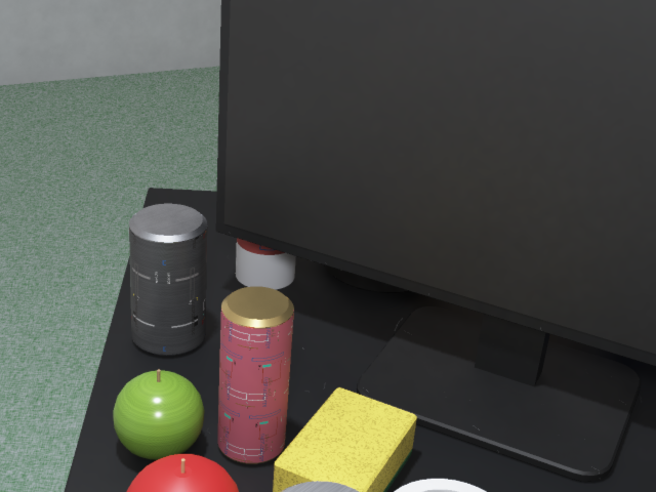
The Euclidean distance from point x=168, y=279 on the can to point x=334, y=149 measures 17.8cm.
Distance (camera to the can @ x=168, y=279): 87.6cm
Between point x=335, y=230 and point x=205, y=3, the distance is 272.6cm.
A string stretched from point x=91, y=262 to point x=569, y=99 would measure 179.6cm.
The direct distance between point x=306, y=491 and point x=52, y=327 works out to 164.5cm.
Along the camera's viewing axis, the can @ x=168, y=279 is 87.6cm out.
